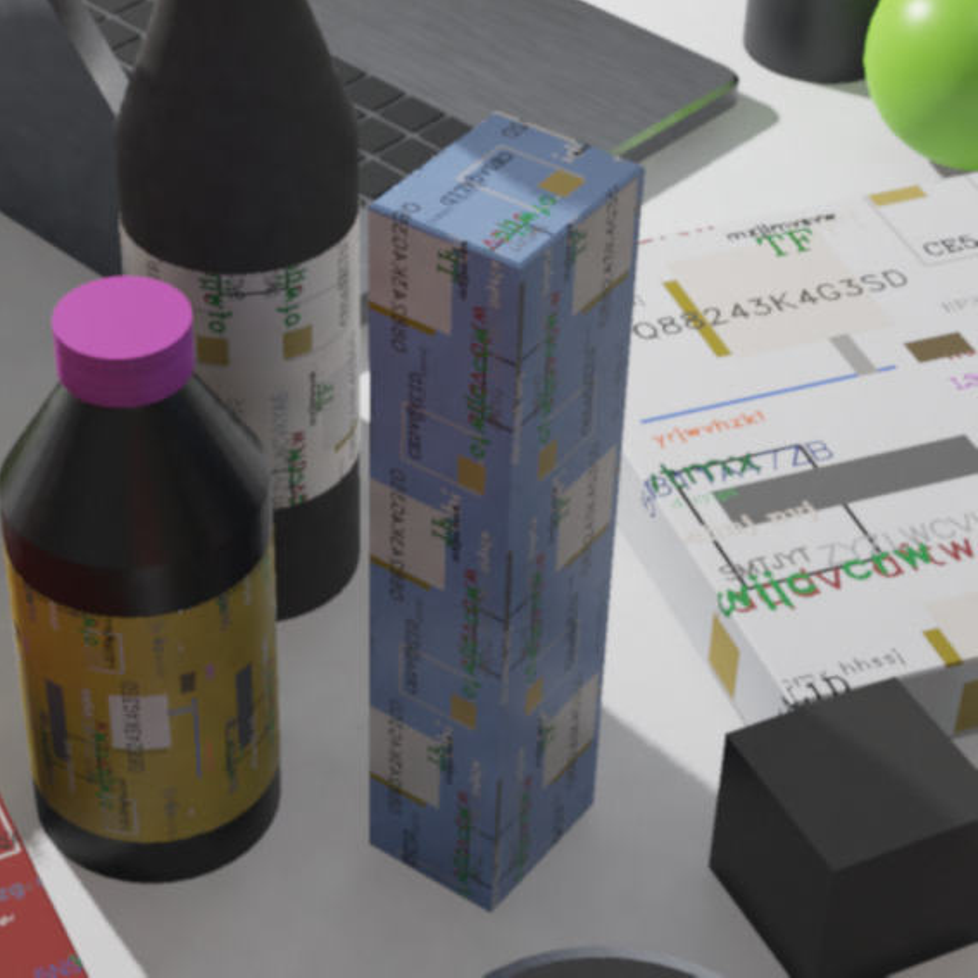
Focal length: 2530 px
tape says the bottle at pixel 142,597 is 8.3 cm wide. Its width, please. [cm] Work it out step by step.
Actual size ≈ 8.3 cm (your figure)
Answer: 8.3 cm
